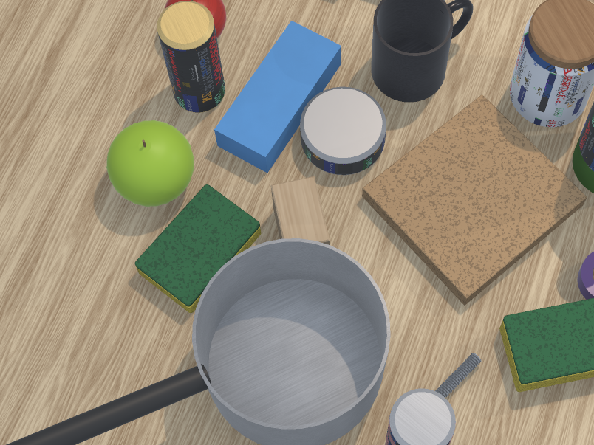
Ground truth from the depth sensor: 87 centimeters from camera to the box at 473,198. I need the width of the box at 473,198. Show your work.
Distance ≈ 87.0 cm, as given
Opposite edges: (411, 248), (533, 145)
Apparent size = √((533 - 411)² + (248 - 145)²) = 160 px
Focal length ≈ 1230 px
Actual size = distance × apparent size / focal length = 87.0 × 160 / 1230 = 11.3 cm
